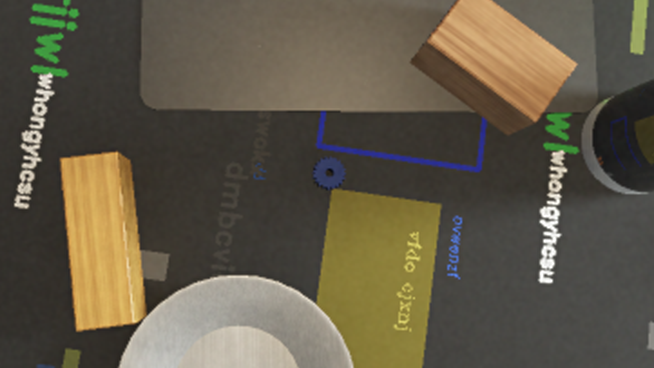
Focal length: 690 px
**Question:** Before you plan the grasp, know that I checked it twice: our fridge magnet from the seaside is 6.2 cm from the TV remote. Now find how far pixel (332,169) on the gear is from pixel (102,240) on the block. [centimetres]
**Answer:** That's roughly 14.5 cm.

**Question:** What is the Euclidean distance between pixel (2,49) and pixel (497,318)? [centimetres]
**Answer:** I'd say 35.9 cm.

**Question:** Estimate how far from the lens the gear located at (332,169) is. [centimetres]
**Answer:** About 43.2 cm from the camera.

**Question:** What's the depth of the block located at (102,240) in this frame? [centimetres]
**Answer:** Close to 38.3 cm.

